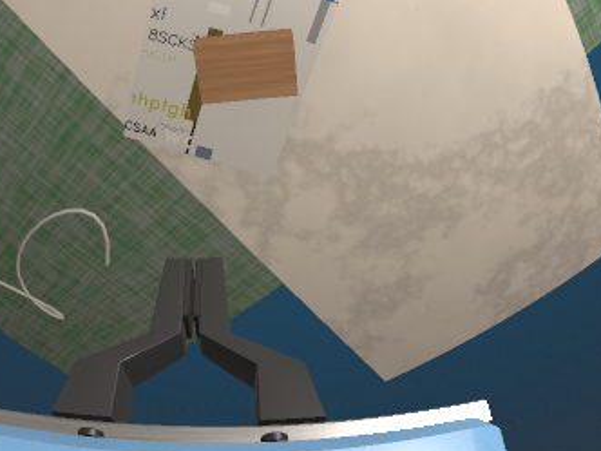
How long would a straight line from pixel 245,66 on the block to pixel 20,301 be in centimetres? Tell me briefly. Estimated: 36.2 cm.
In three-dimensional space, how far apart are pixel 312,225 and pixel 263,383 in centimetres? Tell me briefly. Estimated: 29.3 cm.
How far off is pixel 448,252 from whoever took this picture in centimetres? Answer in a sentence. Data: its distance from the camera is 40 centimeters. I'll go with the given 40 cm.
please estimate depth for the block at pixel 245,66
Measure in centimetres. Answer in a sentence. The depth is 25.6 cm.
